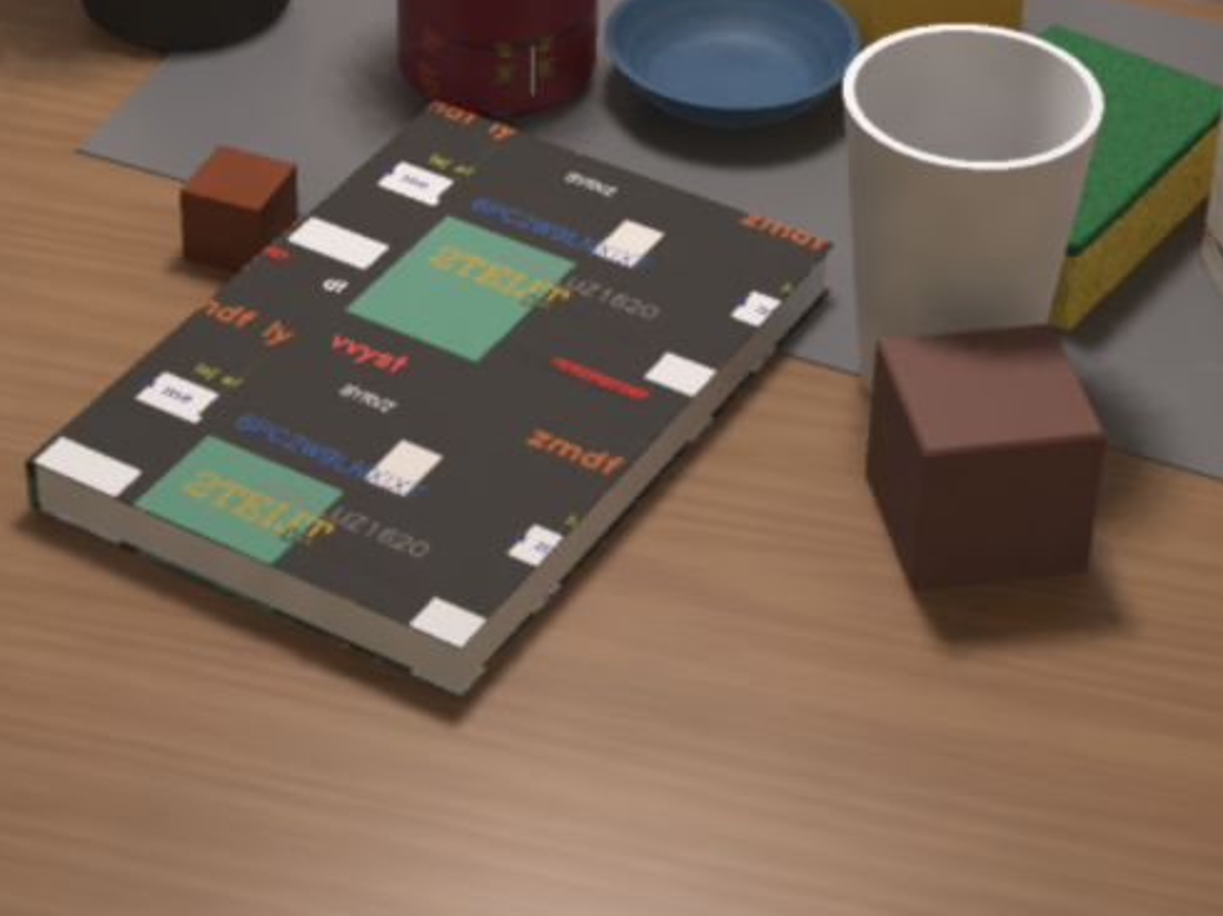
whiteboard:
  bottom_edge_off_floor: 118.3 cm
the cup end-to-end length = 9.5 cm
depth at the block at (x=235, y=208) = 114.8 cm
